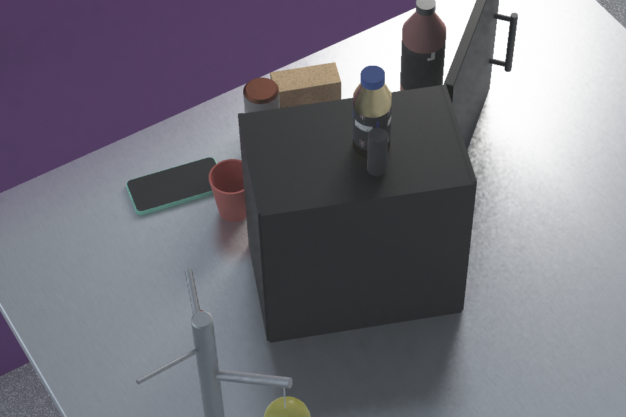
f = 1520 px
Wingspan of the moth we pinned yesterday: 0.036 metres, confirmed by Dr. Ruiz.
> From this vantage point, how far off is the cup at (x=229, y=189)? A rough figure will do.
Around 2.3 metres.
